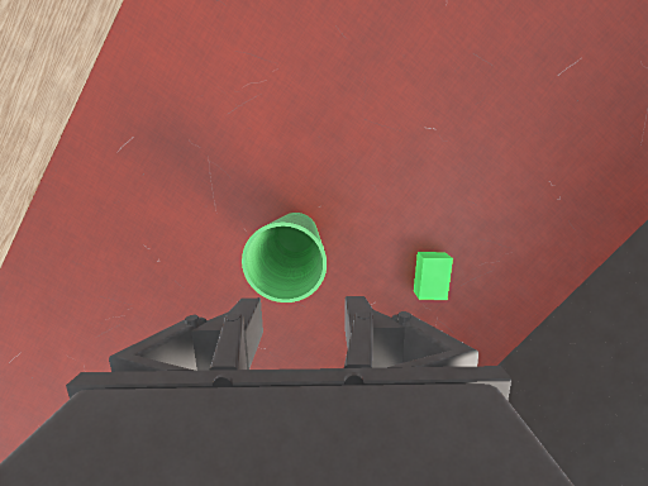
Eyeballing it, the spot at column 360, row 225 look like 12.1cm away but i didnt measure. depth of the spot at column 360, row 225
~33.8cm
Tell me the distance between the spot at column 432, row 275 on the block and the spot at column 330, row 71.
~23.4cm
